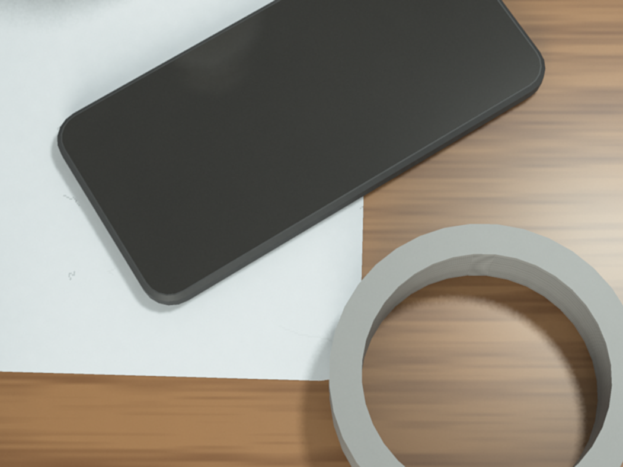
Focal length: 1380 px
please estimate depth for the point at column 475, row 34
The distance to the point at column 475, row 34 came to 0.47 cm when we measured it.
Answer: 0.47 cm can't be right. It looks like about 0.47 m.
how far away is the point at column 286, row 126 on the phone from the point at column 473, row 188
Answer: 0.066 m
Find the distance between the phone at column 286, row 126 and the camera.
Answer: 0.461 m
